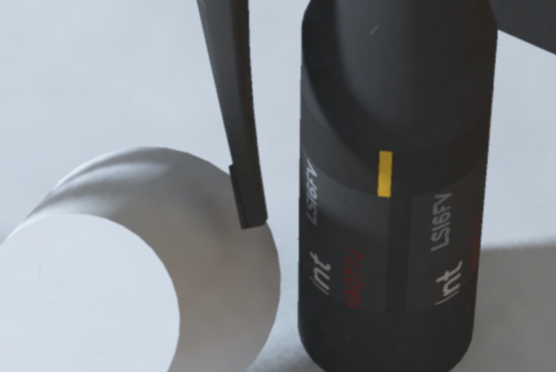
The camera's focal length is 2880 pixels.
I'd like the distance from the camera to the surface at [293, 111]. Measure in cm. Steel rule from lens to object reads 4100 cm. It looks closer to 105.1 cm, so I'd double-check that 4100 cm.
